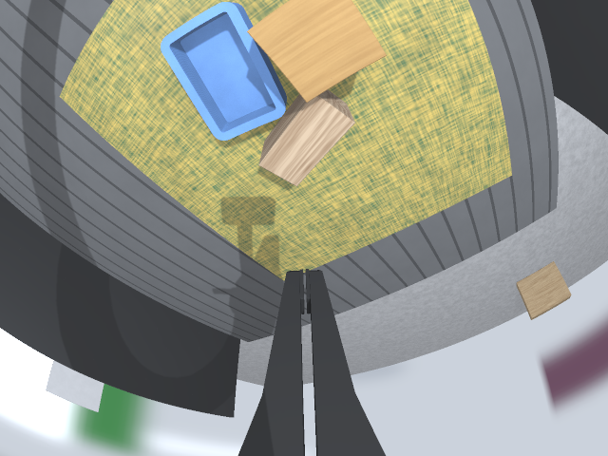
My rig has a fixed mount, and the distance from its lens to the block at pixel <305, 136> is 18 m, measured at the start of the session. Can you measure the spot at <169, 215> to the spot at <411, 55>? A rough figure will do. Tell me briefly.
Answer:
Straight line: 0.32 m.
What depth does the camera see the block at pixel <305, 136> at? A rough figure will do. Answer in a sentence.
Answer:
18 m can't be right. It looks like about 0.19 m.
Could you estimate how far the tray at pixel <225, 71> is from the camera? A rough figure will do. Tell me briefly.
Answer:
Close to 0.19 m.
